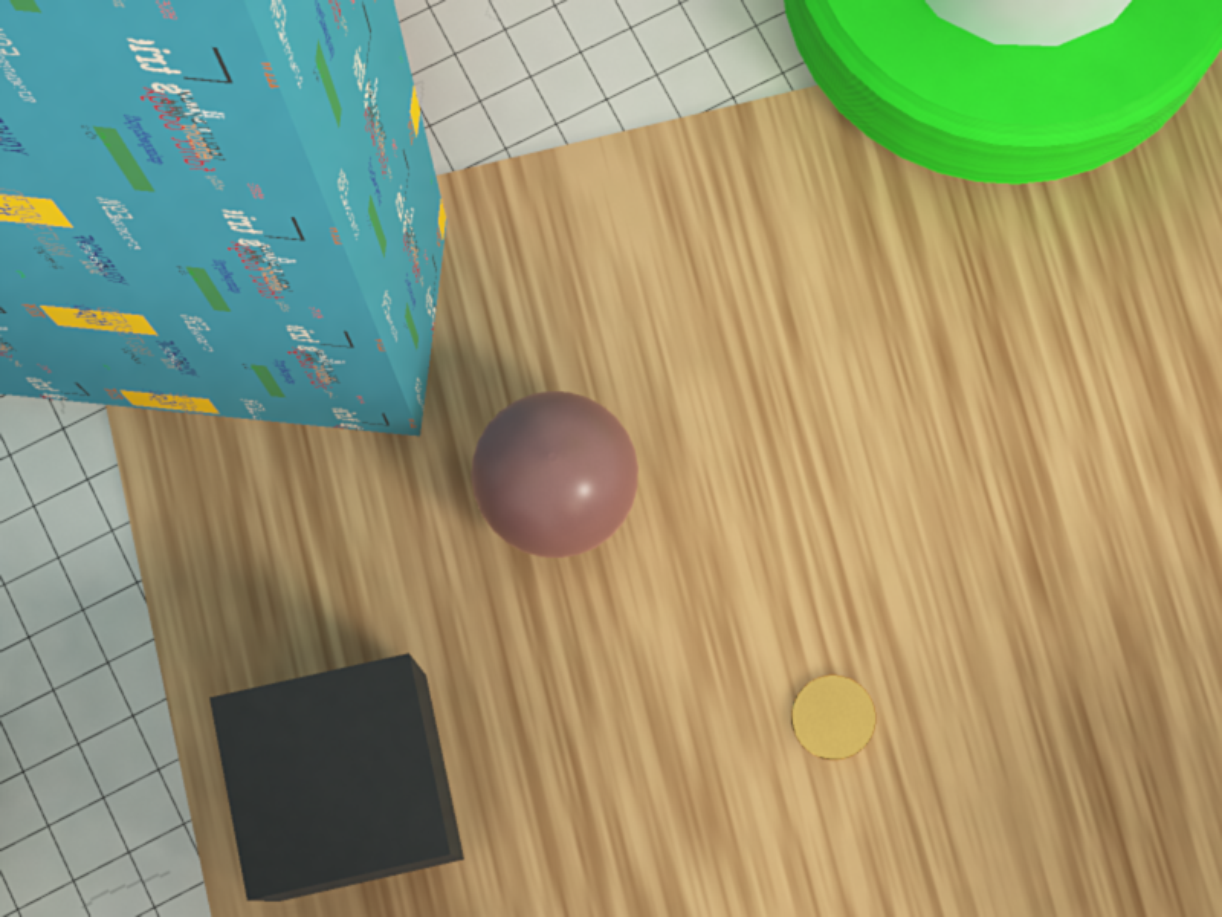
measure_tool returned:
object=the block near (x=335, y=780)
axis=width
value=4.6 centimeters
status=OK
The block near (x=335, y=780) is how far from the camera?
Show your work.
Actual span ≈ 4.6 cm (given)
Endpoints: (230, 802), (441, 755)
Span in pixels = √((441 - 230)² + (802 - 755)²) = 216 px
Focal length ≈ 2160 px
Depth = focal length × actual span / span in pixels = 2160 × 4.6 / 216 = 46.0 cm
